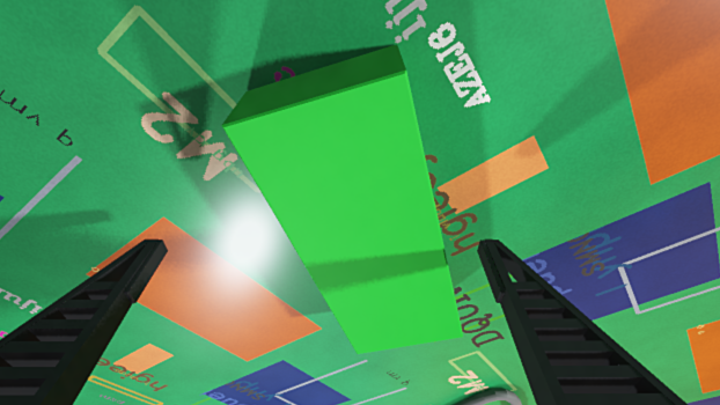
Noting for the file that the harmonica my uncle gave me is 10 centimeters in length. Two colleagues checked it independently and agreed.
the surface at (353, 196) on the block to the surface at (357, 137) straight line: 1.5 centimeters
